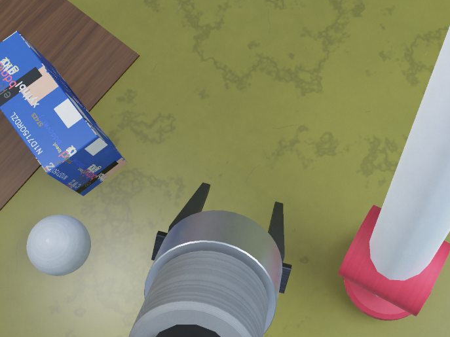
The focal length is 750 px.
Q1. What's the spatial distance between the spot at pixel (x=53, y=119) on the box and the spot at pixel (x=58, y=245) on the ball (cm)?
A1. 11.3

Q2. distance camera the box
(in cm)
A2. 66.2

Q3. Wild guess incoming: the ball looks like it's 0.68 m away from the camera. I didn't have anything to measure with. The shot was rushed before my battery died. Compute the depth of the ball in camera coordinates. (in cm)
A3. 67.2

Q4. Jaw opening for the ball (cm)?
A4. 5.5

